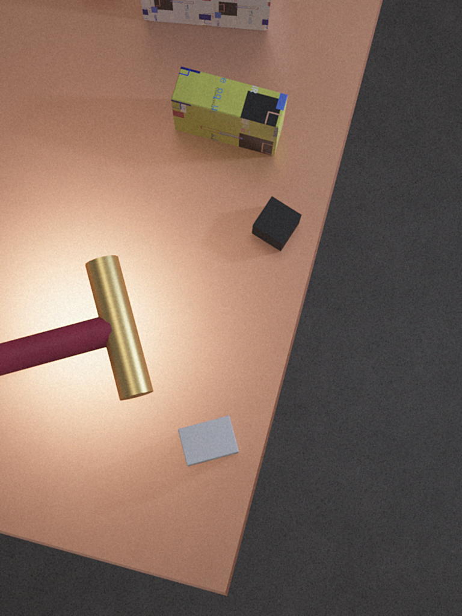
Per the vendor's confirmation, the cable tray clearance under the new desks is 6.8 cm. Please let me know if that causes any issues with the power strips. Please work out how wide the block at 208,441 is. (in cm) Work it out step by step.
Depth ≈ 76.6 cm
Opposite edges: (182, 448), (233, 434)
Apparent span = sqrt((233 - 182)^2 + (448 - 434)^2) = 53 px
Focal length ≈ 1040 px
Real span = depth * apparent span / focal length = 76.6 * 53 / 1040 = 3.9 cm
